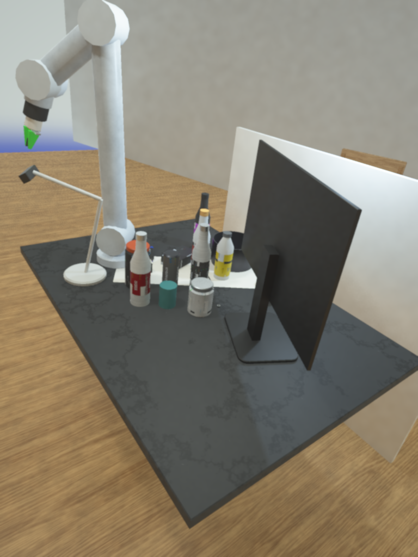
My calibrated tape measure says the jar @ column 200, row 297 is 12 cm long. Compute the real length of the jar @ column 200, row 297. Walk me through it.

Real span = 12.0 cm (given)
No estimate is needed, so the answer is 12.0 cm.
